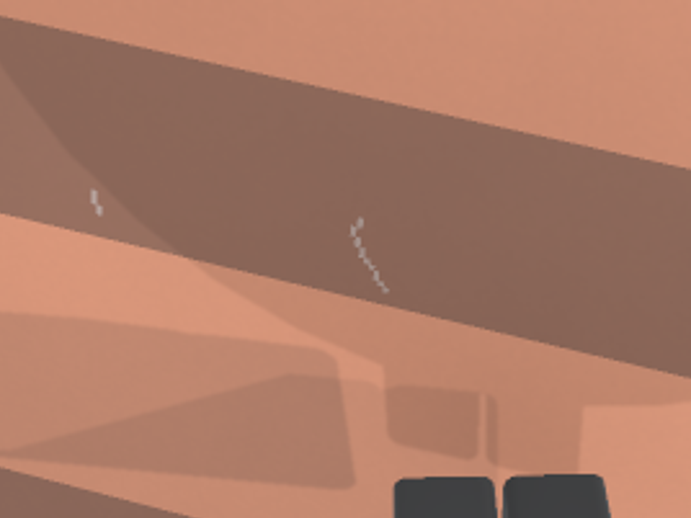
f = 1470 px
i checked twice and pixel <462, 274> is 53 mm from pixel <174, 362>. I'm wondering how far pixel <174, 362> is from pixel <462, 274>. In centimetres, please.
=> 5.3 centimeters
